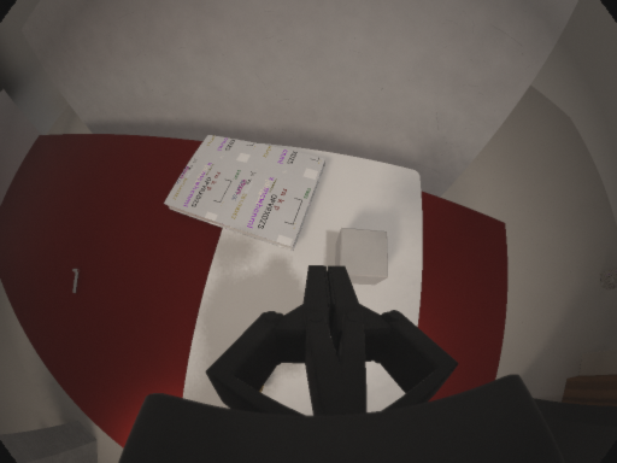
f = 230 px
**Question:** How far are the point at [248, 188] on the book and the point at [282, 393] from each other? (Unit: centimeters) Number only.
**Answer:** 24.4

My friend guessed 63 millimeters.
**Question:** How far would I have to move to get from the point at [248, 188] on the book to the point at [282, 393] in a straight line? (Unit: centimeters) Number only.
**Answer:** 24.4

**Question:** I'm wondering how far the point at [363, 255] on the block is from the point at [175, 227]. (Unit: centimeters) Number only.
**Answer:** 24.3

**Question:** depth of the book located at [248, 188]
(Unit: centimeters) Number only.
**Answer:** 28

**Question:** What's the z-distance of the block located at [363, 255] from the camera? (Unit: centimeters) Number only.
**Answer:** 21.6

